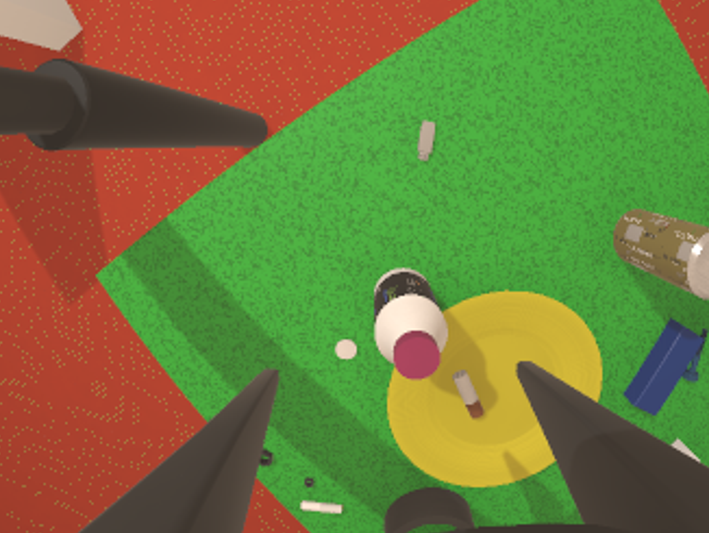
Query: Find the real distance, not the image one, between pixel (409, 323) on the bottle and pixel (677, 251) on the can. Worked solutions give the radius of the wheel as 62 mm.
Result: 212 mm
